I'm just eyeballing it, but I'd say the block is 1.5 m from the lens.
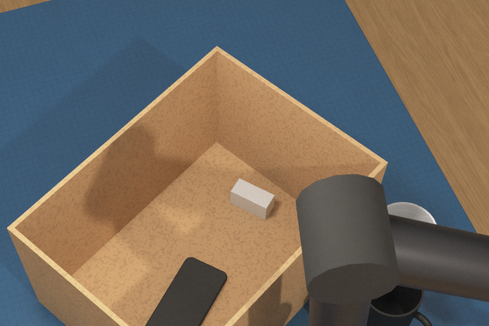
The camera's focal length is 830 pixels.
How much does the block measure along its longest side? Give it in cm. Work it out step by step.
Distance ≈ 127.9 cm
Endpoints: (232, 189), (272, 208)
Size in pixels = sqrt((272 - 232)^2 + (208 - 189)^2) = 44 px
Real size = distance * size in pixels / focal length = 127.9 * 44 / 830 = 6.8 cm
